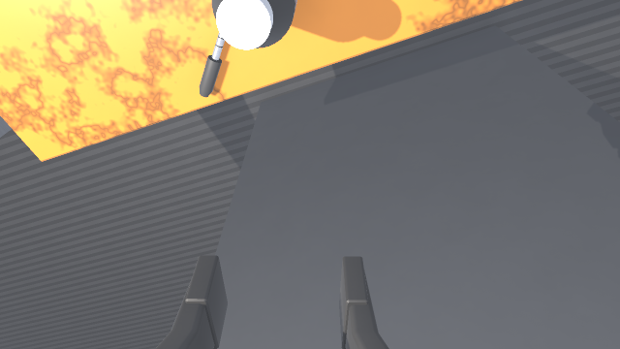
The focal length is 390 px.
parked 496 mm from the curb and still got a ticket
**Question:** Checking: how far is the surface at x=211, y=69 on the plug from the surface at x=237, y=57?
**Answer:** 25 mm

